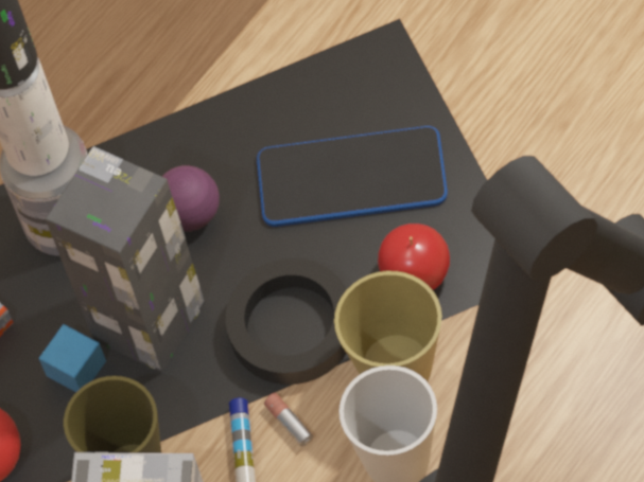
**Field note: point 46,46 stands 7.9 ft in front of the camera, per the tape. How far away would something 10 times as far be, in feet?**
79 ft

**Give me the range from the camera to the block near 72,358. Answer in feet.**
approximately 5.1 ft

